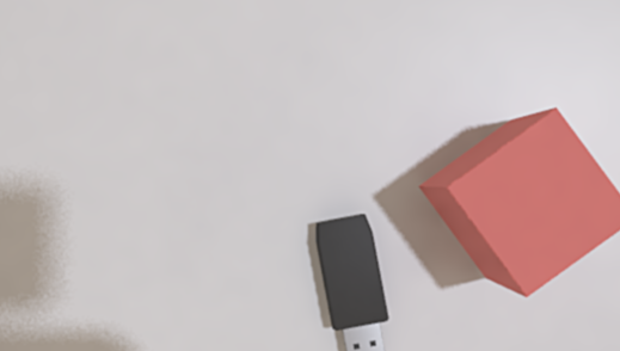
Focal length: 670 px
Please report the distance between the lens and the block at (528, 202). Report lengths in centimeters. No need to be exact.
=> Estimated at 19 cm.
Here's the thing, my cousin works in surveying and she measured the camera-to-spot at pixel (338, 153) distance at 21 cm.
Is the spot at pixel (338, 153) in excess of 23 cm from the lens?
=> nope
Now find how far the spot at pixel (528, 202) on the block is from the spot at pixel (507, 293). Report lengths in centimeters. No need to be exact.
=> I get 5 cm.
